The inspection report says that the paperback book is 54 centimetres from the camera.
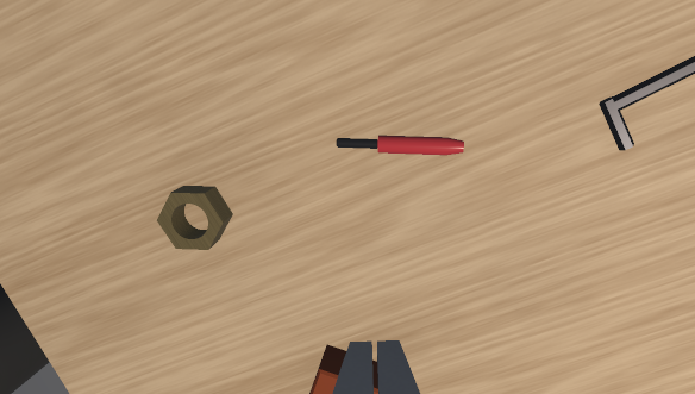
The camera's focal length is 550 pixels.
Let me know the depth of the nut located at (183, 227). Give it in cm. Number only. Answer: 25.2
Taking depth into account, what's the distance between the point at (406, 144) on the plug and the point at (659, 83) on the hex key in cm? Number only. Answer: 10.3
